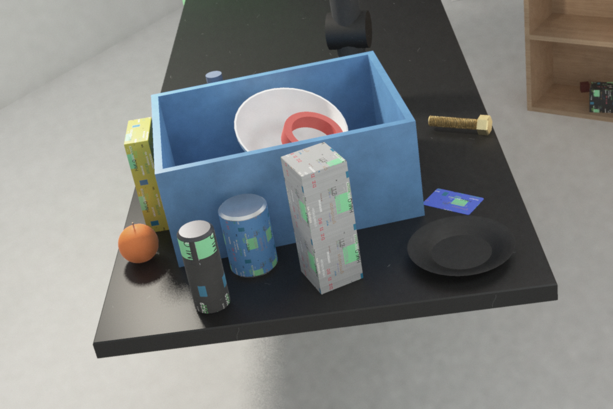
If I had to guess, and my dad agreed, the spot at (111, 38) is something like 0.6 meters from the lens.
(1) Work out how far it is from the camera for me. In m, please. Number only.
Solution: 4.4
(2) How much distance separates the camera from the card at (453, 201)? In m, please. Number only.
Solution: 1.6
